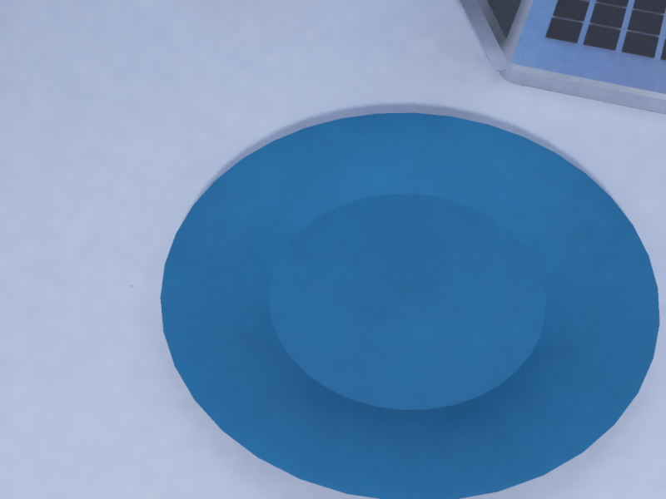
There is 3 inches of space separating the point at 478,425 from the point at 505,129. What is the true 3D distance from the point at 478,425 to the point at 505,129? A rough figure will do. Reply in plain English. Straight line: 3 inches.
